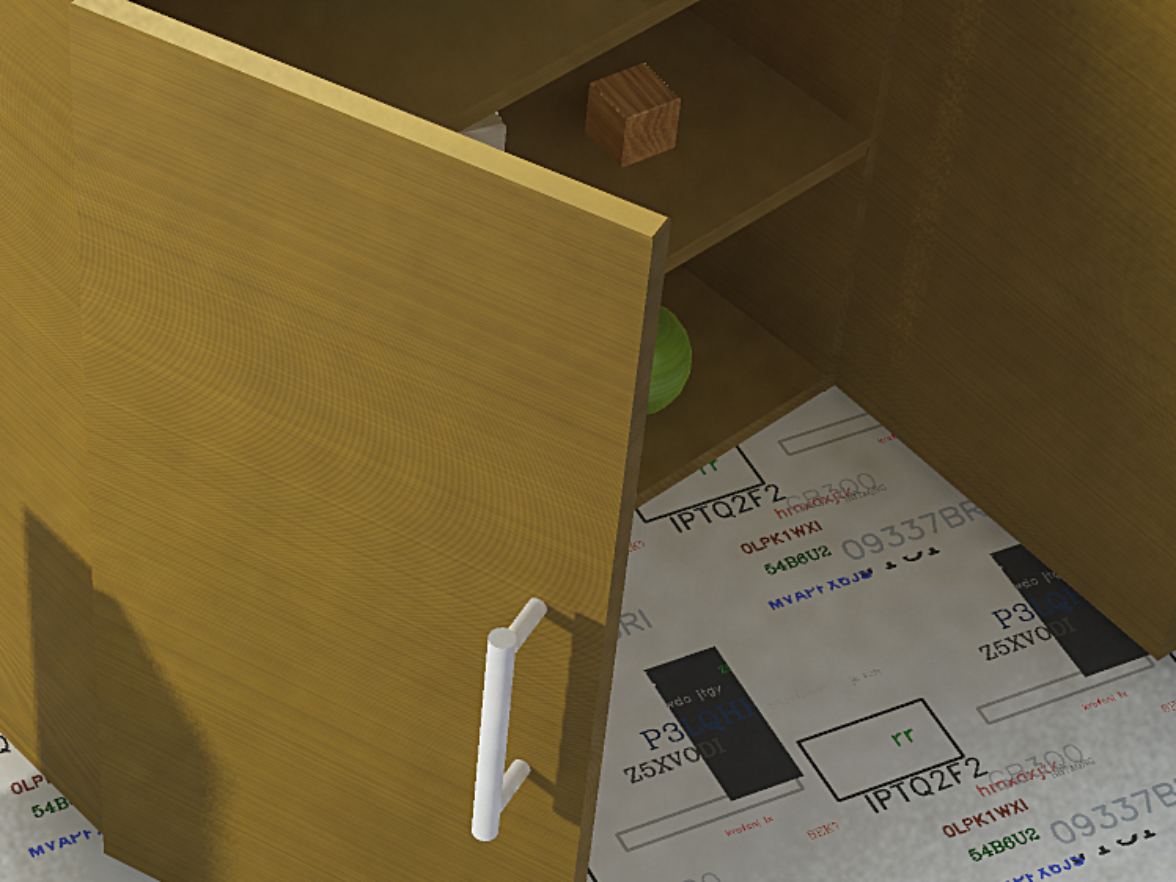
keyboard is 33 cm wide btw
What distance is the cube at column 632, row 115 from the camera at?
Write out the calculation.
True size ≈ 4.9 cm
Edge pixels: (587, 132), (678, 97)
Size in the image = √((678 - 587)² + (132 - 97)²) = 97 px
Focal length ≈ 3490 px
Distance = focal length × true size / size in the image = 3490 × 4.9 / 97 = 176.3 cm
